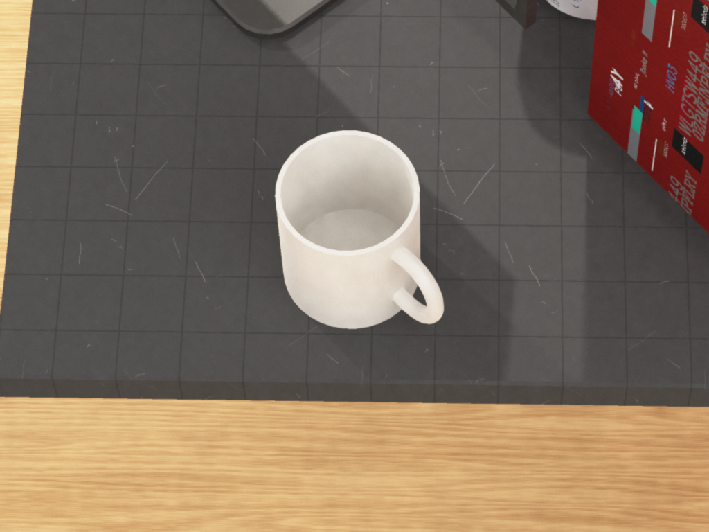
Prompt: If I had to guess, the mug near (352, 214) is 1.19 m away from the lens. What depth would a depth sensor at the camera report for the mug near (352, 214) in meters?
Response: The mug near (352, 214) sits about 1.65 m away.

